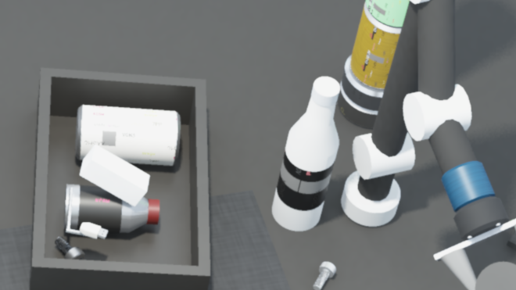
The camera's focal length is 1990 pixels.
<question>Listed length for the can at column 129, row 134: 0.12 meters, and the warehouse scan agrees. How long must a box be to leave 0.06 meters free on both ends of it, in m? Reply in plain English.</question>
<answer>Going by the figure you gave, it's 0.24 meters.</answer>
